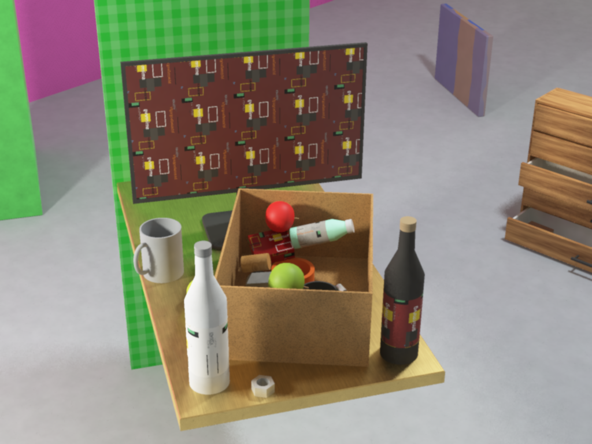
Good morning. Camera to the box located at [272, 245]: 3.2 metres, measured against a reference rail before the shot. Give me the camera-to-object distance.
3.2 metres
